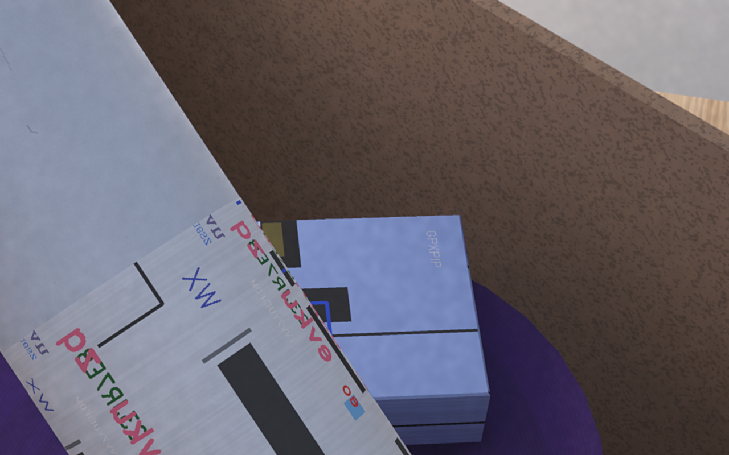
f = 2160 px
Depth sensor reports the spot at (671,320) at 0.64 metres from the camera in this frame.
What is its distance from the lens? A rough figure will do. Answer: 0.64 metres, going by the figure you gave.
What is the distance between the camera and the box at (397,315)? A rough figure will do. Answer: The depth is 0.59 metres.
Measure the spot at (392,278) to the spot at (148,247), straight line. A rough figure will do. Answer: I get 0.13 metres.
